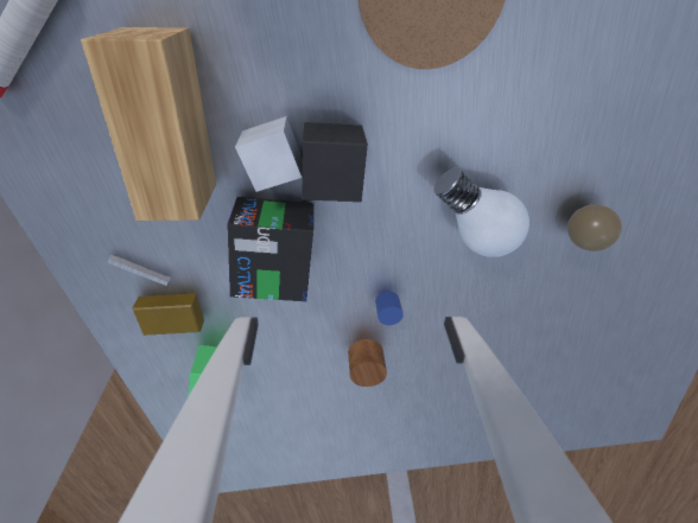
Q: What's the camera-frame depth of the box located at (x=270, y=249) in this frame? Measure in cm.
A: About 31.9cm
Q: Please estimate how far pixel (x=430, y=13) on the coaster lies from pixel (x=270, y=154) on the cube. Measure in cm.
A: About 14cm
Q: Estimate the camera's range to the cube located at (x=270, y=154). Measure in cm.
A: About 28.7cm
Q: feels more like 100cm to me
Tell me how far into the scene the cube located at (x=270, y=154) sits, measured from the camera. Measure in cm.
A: About 28.7cm
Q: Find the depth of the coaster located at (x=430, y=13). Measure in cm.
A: About 27.2cm
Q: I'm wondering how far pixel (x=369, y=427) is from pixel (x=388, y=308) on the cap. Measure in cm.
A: About 22cm
